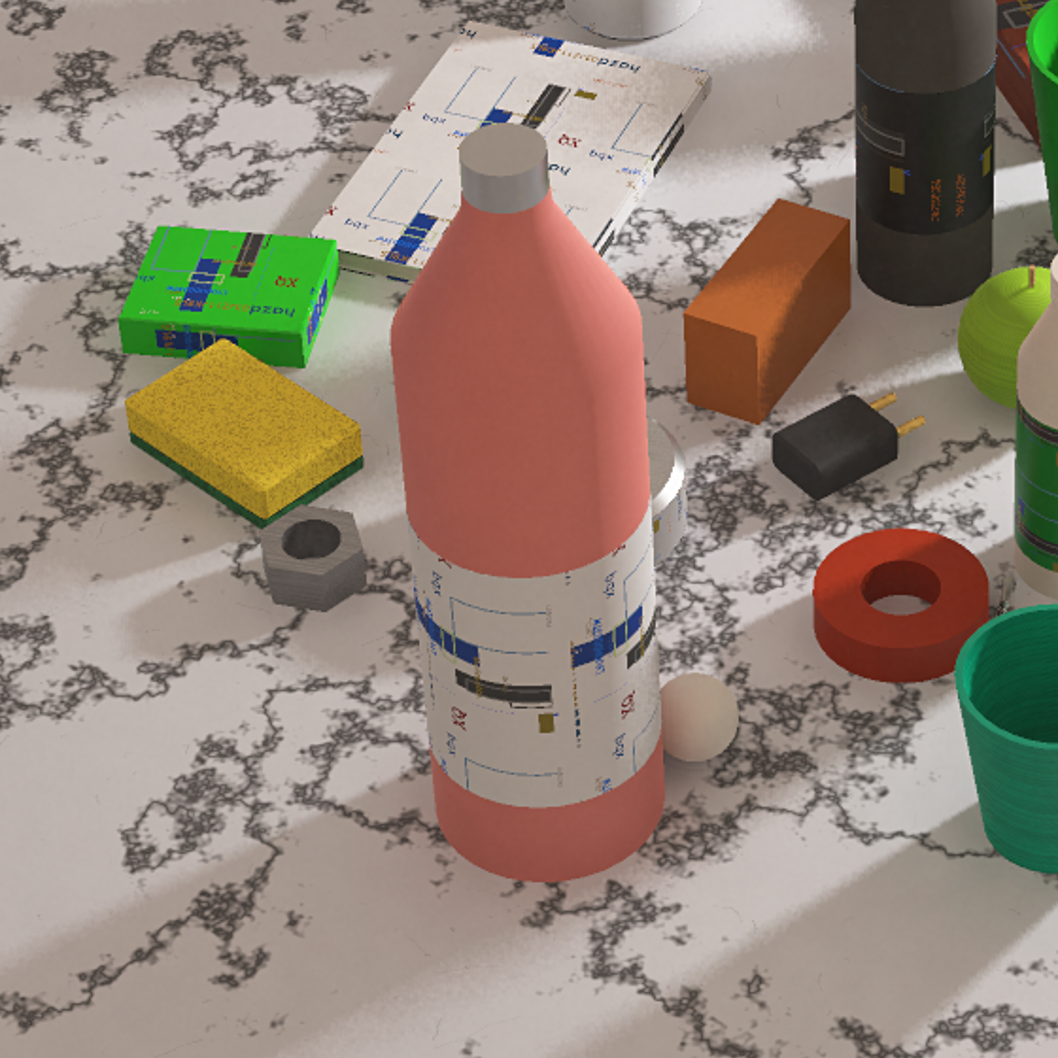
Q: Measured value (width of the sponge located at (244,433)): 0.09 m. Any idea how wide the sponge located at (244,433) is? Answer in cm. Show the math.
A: True span ≈ 9.0 cm, as given
No estimate is needed, so the answer is 9.0 cm.
